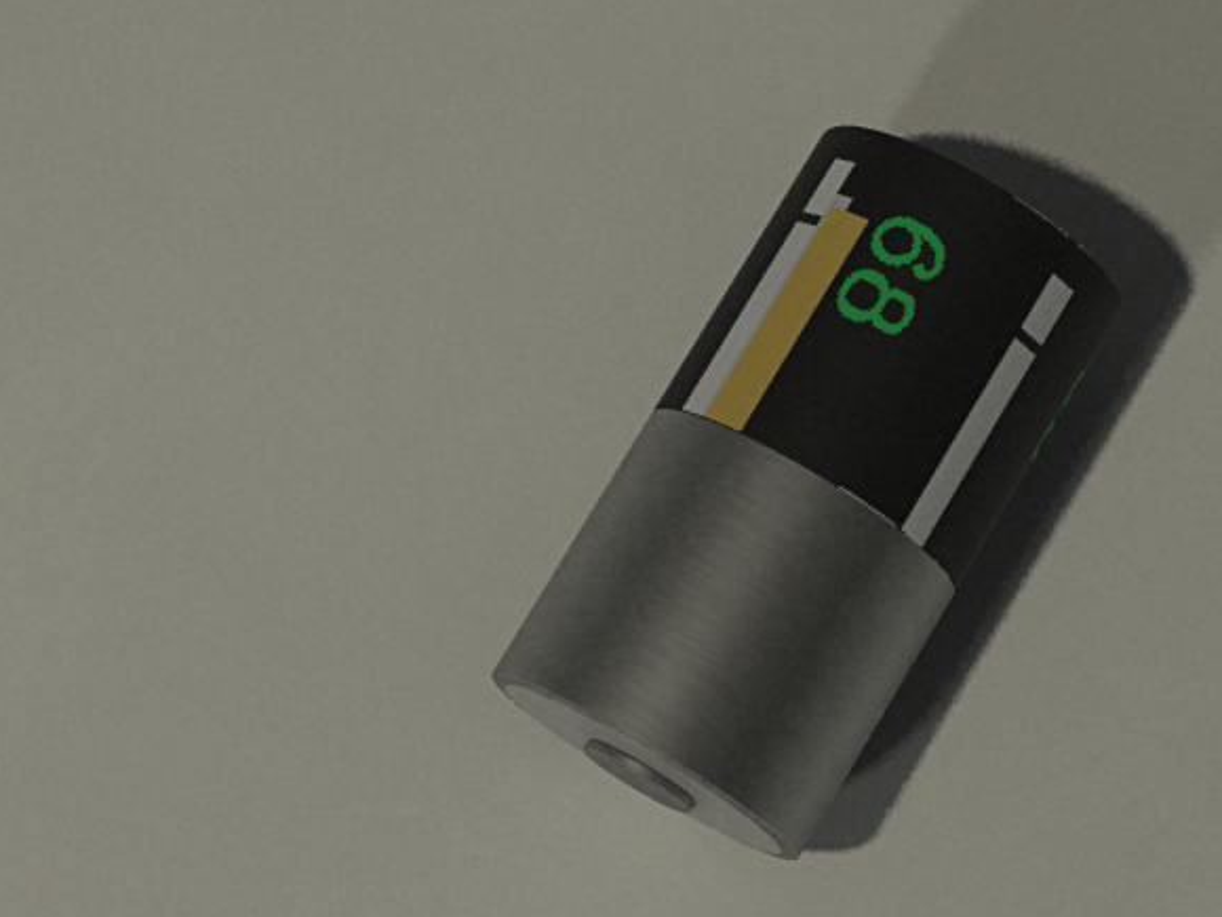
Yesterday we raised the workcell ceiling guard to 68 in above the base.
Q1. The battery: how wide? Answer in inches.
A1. 1.3 in

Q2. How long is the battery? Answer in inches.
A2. 2.5 in

